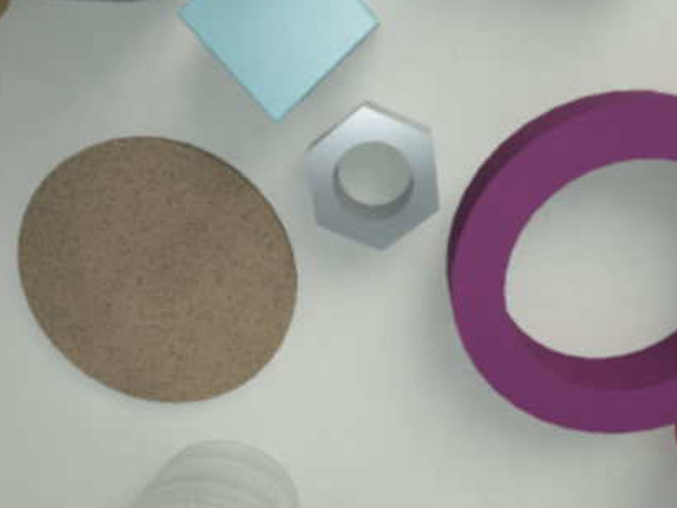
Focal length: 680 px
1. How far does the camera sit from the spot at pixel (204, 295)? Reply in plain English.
Measured from the camera, the spot at pixel (204, 295) is 241 mm away.
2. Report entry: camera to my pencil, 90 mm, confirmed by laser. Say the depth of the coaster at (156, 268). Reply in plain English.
The scene depth at the coaster at (156, 268) is 239 mm.
